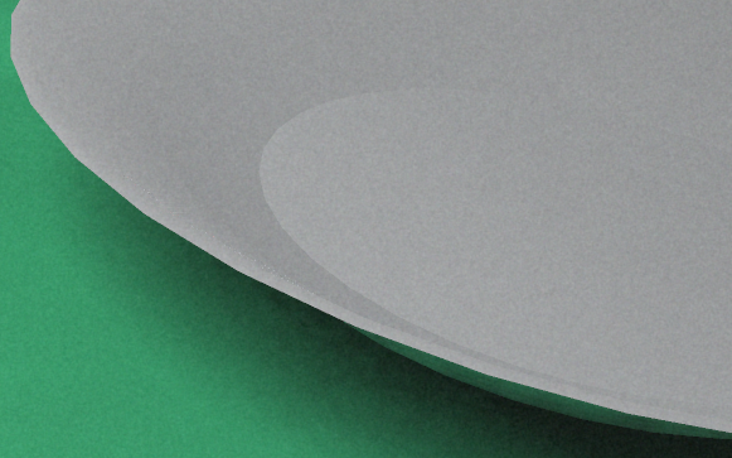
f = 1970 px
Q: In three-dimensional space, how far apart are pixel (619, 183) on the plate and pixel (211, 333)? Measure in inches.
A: 3.9 inches.
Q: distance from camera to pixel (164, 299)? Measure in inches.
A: 11.9 inches.
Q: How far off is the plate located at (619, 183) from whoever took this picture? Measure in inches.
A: 14.3 inches.
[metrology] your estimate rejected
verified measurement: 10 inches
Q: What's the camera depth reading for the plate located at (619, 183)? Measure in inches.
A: 10 inches.
